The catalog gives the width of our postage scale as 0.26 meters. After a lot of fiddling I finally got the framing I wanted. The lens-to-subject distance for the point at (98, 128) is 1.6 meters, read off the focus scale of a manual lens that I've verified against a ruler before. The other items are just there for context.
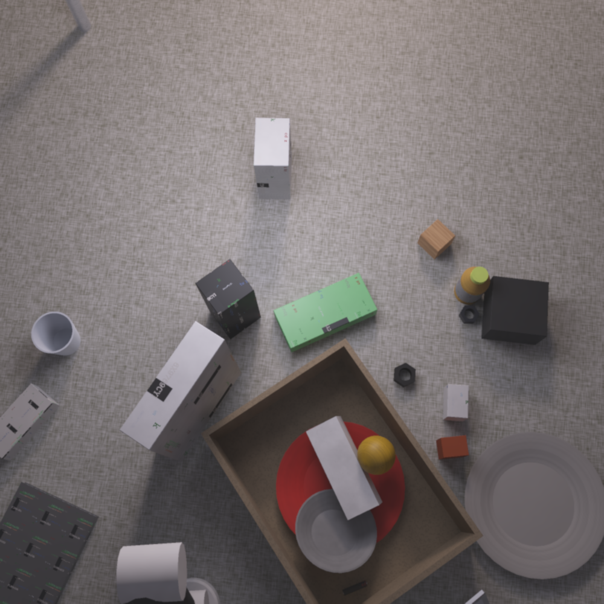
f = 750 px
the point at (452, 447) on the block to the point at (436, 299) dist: 0.3 meters.
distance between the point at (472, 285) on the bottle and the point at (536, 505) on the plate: 0.4 meters.
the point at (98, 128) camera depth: 1.6 meters.
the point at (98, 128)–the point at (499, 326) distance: 0.9 meters.
